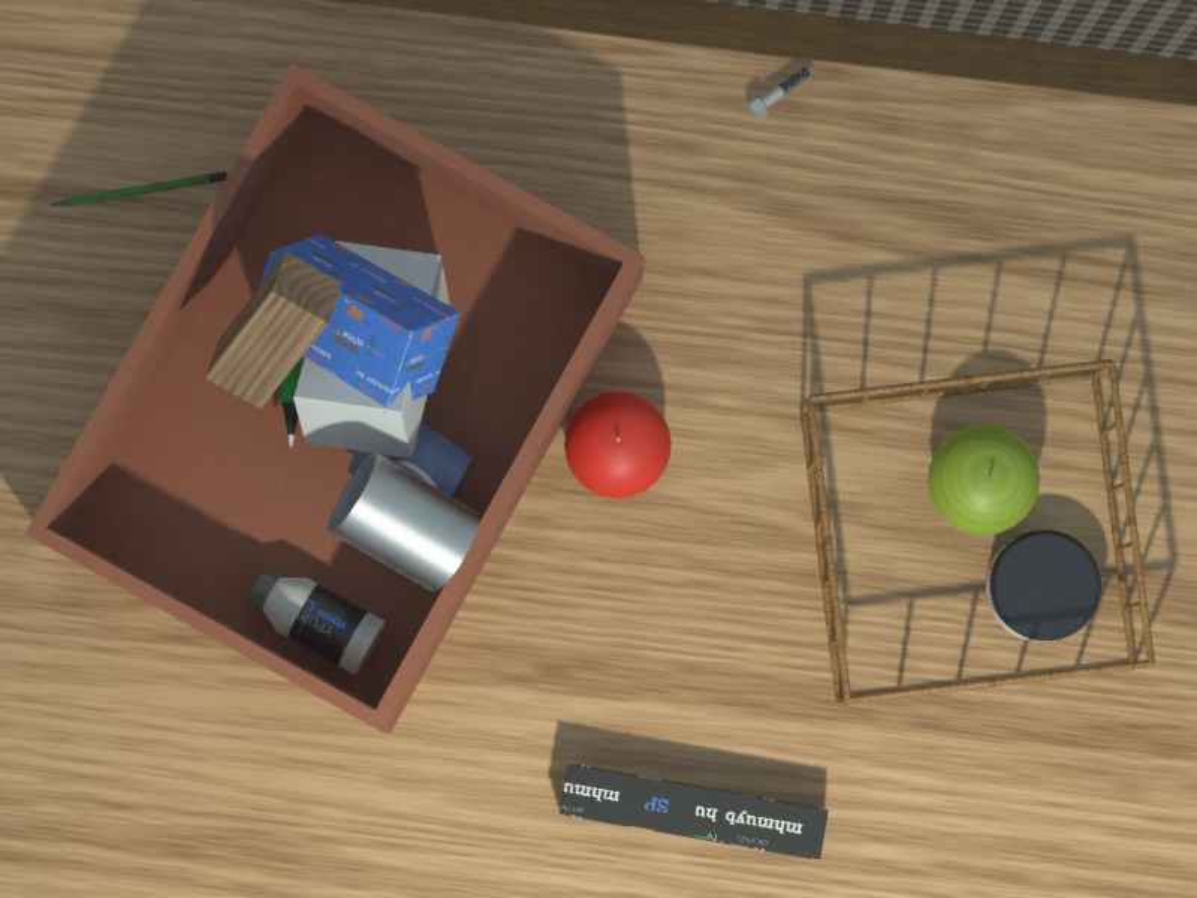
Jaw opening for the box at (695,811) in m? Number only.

0.04

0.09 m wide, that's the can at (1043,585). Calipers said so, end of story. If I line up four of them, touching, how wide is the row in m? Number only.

0.36

